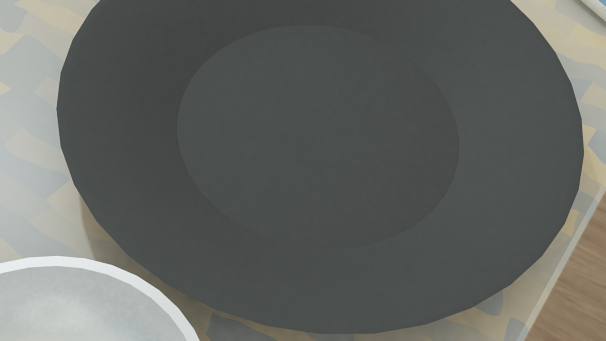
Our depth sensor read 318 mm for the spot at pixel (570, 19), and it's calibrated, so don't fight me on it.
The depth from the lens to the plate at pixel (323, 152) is 271 mm.
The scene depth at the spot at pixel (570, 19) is 318 mm.
